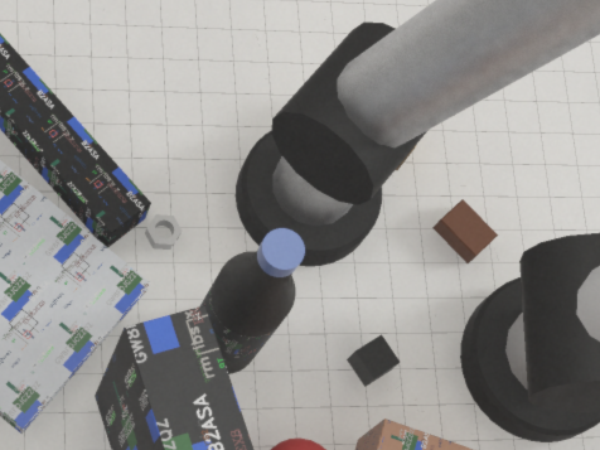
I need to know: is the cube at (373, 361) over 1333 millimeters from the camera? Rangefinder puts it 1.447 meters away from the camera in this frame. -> yes
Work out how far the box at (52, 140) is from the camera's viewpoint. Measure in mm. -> The depth is 1433 millimeters.
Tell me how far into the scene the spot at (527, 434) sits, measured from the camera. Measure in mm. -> 1469 millimeters from the camera.
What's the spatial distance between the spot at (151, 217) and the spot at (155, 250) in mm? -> It comes to 35 millimeters.
